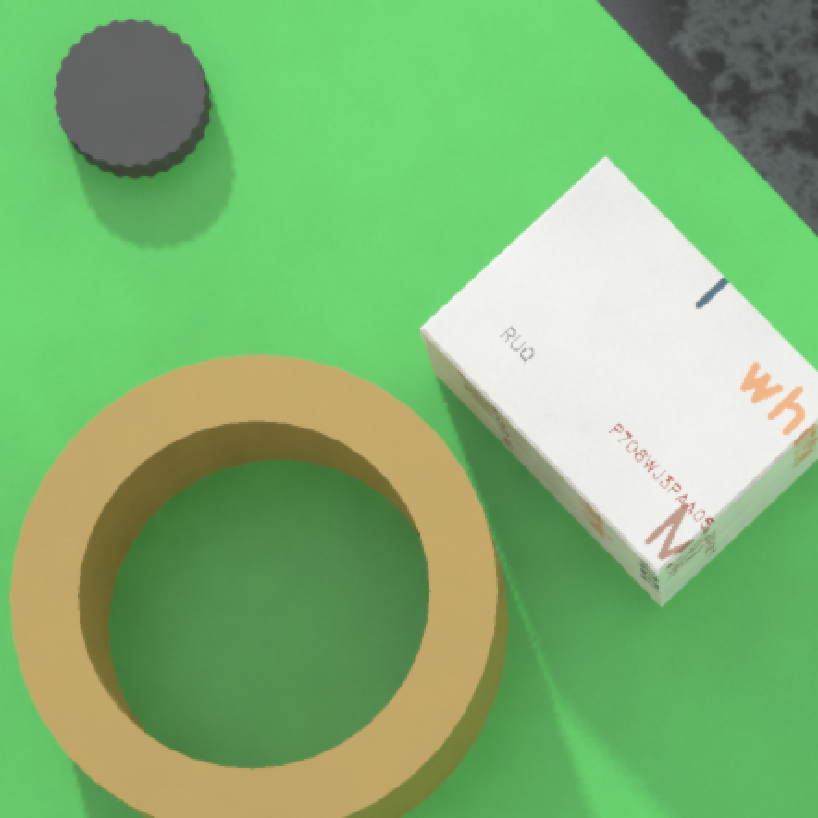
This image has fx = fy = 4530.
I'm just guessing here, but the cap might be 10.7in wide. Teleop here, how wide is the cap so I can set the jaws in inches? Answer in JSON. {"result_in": 1.4}
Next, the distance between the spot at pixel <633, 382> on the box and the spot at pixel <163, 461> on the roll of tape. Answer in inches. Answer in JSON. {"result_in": 4.2}
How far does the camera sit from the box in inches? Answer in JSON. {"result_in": 38.9}
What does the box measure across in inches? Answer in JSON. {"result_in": 3.3}
